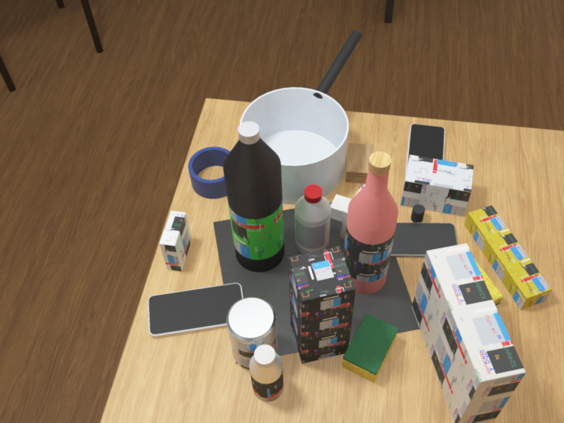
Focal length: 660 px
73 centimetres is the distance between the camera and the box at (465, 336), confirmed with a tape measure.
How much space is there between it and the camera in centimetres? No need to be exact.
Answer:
73 centimetres.
